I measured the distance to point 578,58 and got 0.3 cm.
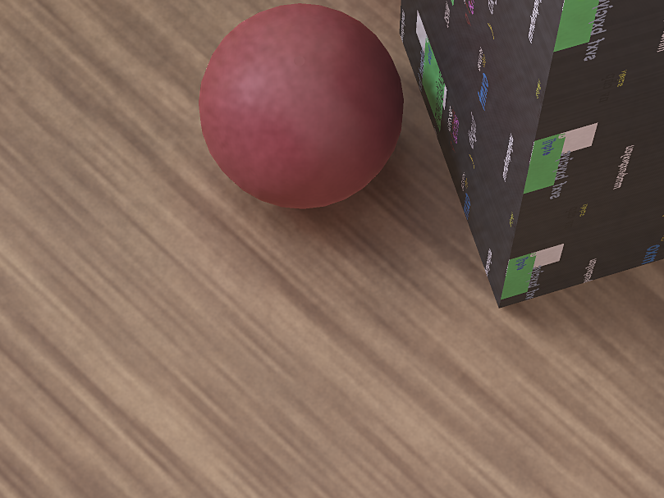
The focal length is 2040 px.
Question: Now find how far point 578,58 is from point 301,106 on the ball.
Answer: approximately 0.087 m

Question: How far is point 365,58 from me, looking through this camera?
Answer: approximately 0.383 m

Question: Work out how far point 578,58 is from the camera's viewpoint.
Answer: That 0.3 cm doesn't fit this picture. I'd estimate 0.3 m.

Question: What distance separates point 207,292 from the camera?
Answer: approximately 0.404 m

